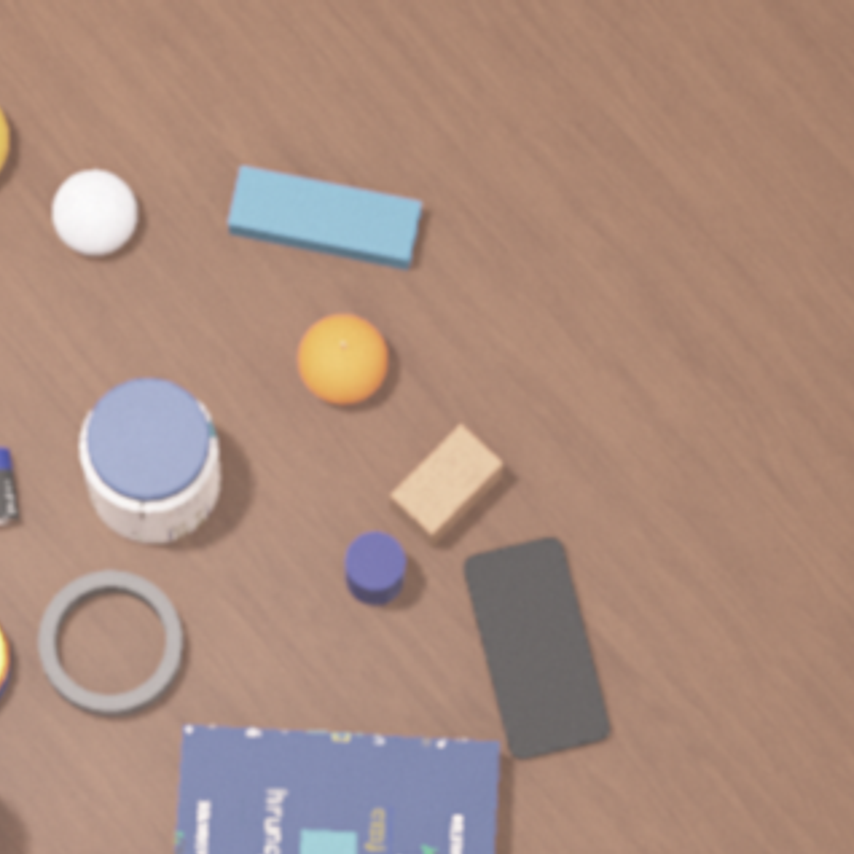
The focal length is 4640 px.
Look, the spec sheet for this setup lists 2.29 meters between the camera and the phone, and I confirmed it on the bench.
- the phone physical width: 0.05 meters
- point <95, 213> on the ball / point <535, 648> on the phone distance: 0.31 meters
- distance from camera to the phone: 2.29 meters
